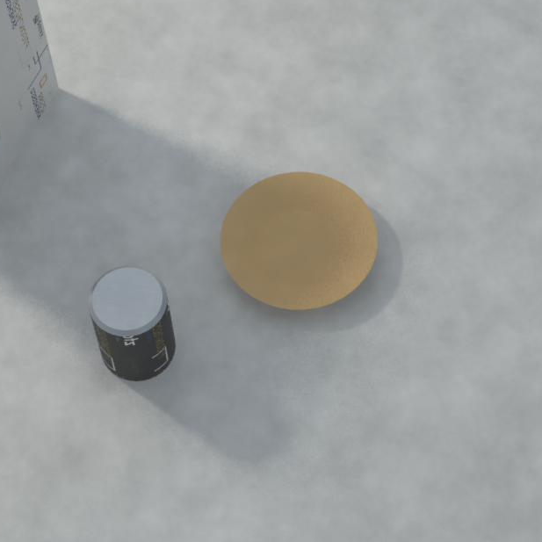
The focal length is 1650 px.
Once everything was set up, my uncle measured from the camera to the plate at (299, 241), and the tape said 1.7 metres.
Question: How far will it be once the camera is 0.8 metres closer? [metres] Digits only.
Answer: 0.9

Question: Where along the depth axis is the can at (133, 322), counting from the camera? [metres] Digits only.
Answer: 1.54

